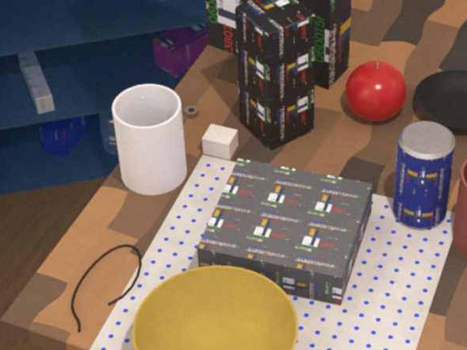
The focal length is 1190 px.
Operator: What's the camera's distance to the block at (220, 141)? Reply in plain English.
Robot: In camera coordinates, the block at (220, 141) has a depth of 1.52 metres.
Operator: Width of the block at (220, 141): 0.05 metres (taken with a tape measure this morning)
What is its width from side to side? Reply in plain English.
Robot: Measured across, the block at (220, 141) comes to 0.05 metres.
